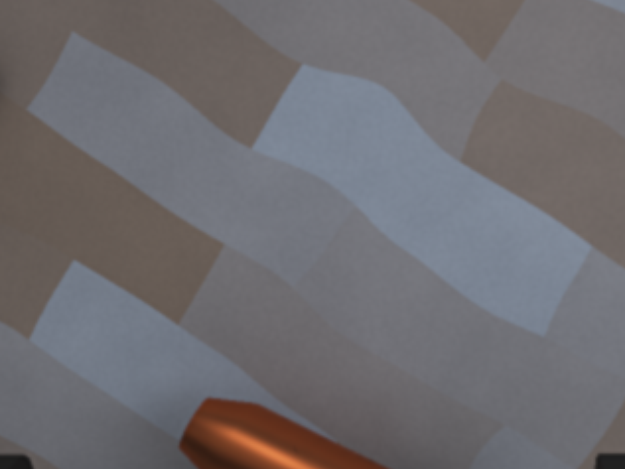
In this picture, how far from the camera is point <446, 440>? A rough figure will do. 0.12m
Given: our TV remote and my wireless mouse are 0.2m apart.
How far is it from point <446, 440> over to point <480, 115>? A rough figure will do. 0.05m
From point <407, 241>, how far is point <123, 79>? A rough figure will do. 0.05m
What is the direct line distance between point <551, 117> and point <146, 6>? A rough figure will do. 0.07m
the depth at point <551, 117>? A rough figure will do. 0.11m
